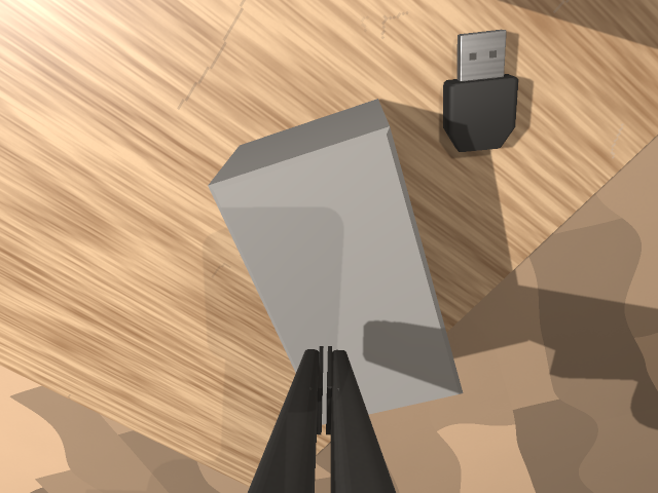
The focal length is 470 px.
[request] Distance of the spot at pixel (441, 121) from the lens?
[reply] 0.141 meters
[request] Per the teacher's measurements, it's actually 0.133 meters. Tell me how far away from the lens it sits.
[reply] 0.133 meters
